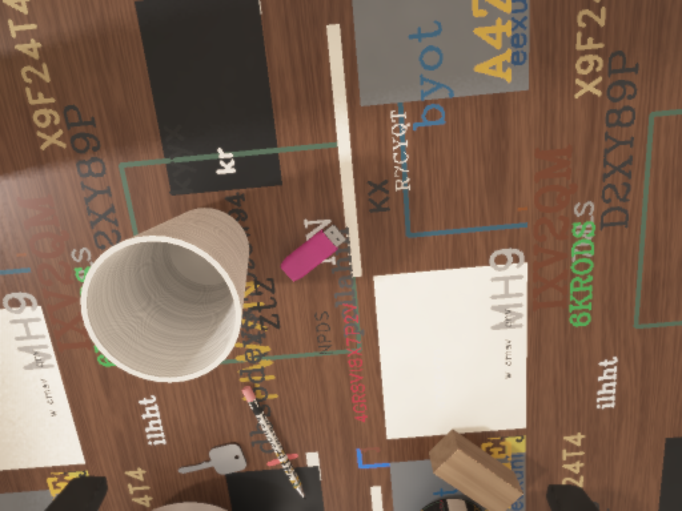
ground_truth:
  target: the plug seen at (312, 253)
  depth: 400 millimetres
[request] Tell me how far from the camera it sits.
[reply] 400 millimetres.
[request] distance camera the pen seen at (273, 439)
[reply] About 451 millimetres.
